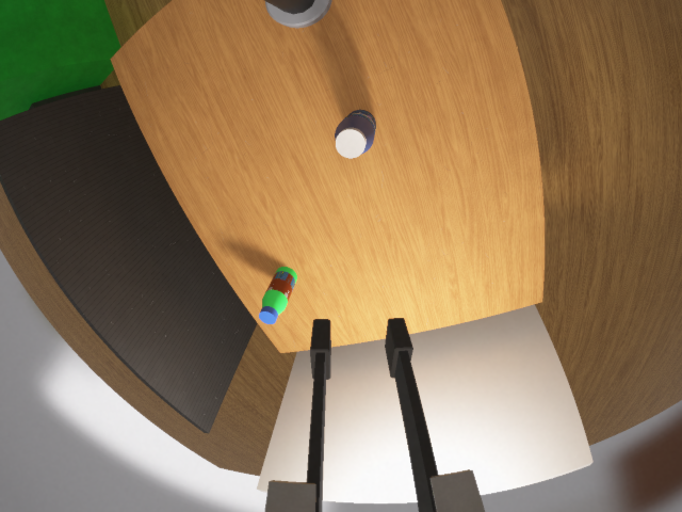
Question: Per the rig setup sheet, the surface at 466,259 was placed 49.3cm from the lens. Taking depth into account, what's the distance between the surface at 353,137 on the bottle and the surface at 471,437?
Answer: 52.5cm

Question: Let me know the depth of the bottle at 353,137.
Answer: 27.6cm

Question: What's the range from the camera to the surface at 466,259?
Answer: 49.3cm

